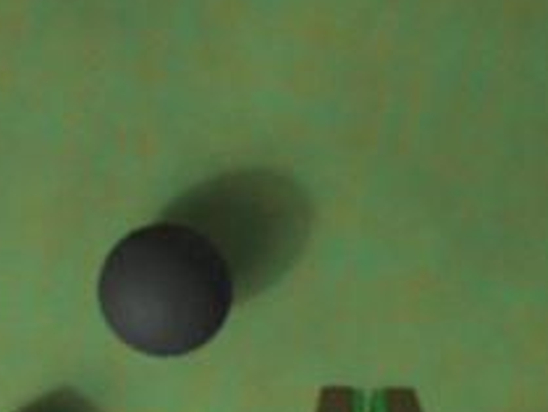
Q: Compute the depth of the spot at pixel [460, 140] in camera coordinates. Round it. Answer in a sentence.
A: The spot at pixel [460, 140] sits 0.29 m from the camera.
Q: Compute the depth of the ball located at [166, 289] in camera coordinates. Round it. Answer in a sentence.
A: The distance from the camera to the ball located at [166, 289] is 0.24 m.
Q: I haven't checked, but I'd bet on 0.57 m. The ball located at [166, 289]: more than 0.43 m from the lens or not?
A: no
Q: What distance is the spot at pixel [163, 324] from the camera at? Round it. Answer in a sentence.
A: The spot at pixel [163, 324] is at a depth of 0.24 m.
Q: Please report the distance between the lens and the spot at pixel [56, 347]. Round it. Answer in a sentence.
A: Measured from the camera, the spot at pixel [56, 347] is 0.28 m away.
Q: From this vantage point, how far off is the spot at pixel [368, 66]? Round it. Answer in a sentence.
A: In camera coordinates, the spot at pixel [368, 66] has a depth of 0.28 m.
